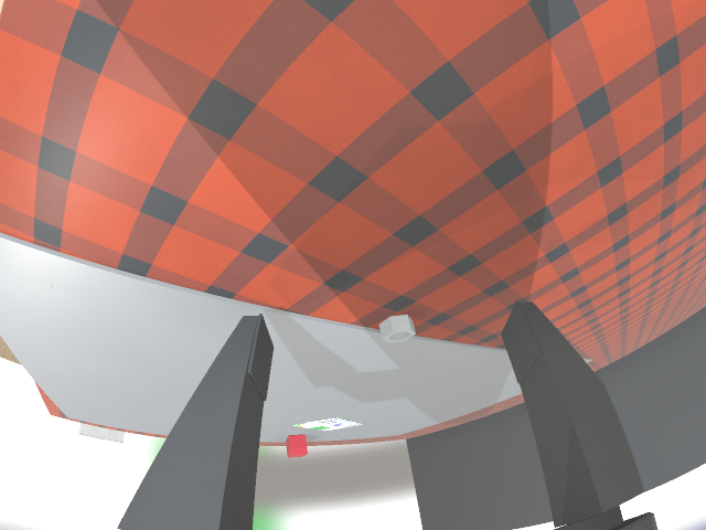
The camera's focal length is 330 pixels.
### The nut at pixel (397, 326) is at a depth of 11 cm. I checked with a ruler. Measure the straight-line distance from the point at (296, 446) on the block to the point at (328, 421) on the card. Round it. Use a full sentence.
As the crow flies, the point at (296, 446) on the block to the point at (328, 421) on the card is 10 cm.

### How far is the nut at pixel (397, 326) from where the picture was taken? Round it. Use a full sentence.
In camera coordinates, the nut at pixel (397, 326) has a depth of 11 cm.

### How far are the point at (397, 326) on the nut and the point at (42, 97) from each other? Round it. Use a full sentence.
Going straight from the point at (397, 326) on the nut to the point at (42, 97) covers 11 cm.

